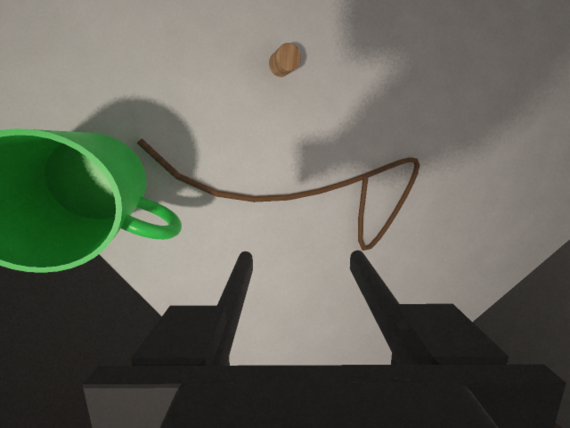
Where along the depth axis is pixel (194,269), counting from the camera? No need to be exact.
29 centimeters.
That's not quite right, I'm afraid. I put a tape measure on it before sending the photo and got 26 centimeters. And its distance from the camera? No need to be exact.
26 centimeters.
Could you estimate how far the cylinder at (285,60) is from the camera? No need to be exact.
22 centimeters.
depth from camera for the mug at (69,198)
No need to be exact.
21 centimeters.
